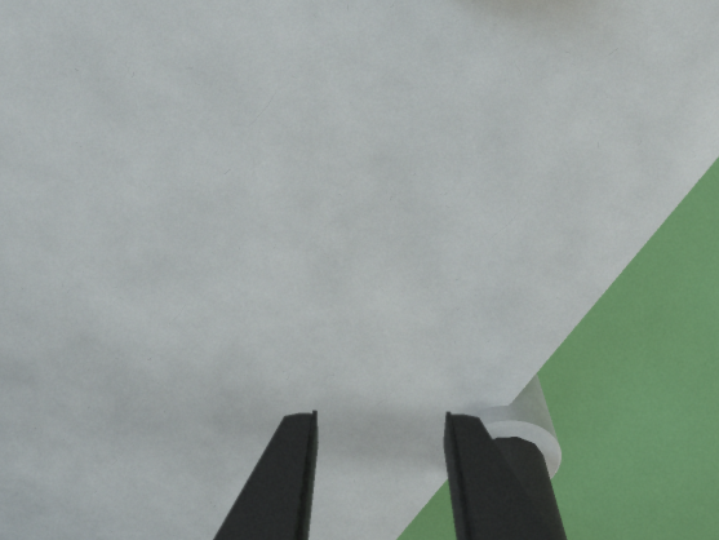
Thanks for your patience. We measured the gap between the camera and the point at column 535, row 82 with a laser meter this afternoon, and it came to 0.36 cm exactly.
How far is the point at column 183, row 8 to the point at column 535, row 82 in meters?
about 0.206 m
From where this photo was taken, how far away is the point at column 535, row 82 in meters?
About 0.365 m, going by the photo. Is 0.36 cm a typo?
